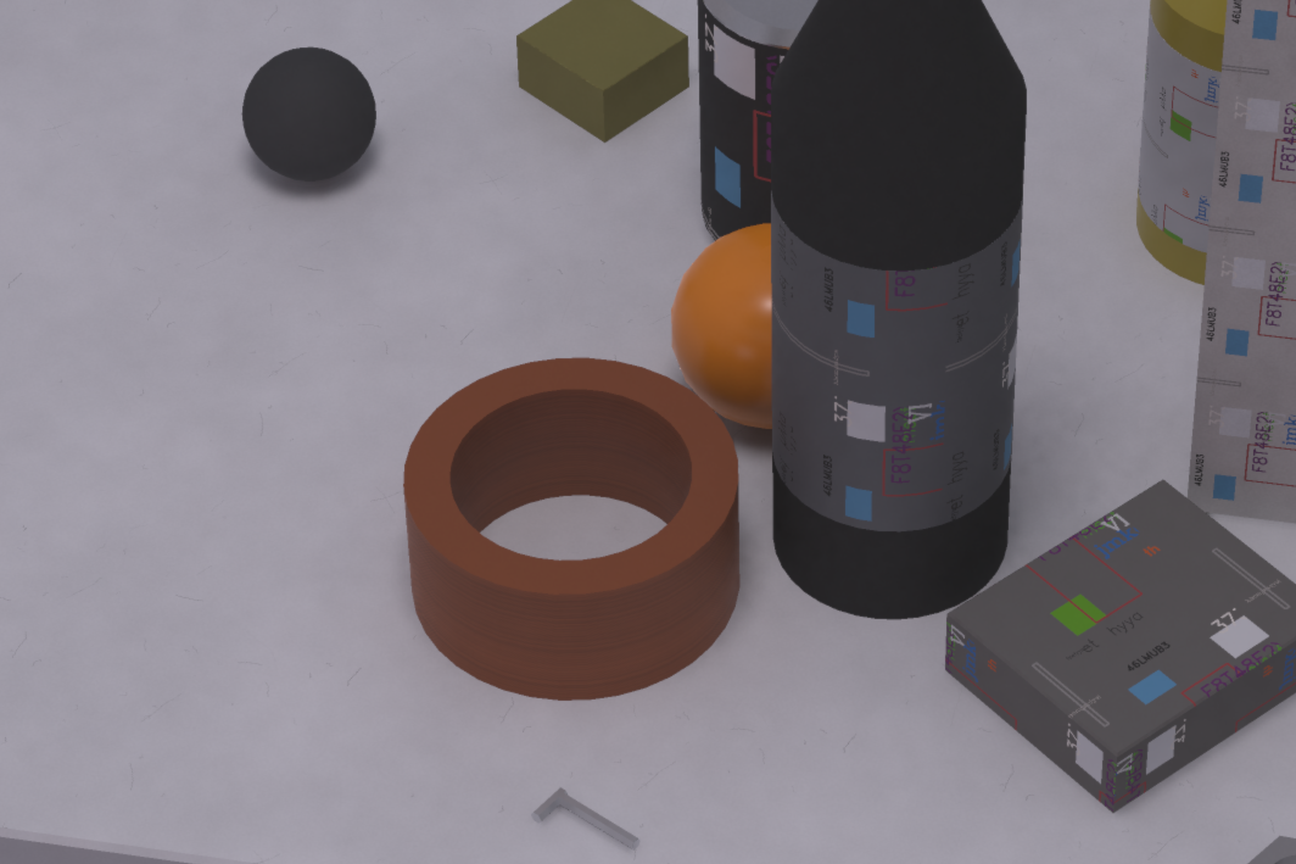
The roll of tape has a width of 10 cm.
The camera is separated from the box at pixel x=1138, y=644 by 151 cm.
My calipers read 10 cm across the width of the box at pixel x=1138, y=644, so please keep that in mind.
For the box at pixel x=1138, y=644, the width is 10 cm.
